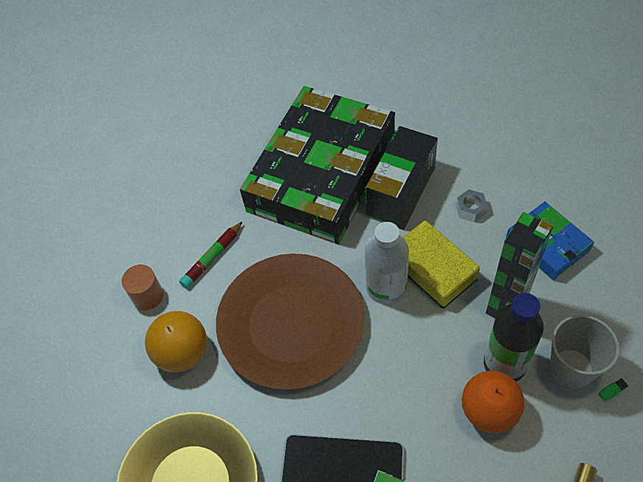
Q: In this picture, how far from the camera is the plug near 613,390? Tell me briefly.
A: I'd say 911 mm.
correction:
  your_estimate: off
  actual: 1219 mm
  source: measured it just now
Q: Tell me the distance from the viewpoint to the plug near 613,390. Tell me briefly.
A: It's 1219 mm away.
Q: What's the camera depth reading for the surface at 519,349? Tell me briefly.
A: The depth is 1131 mm.
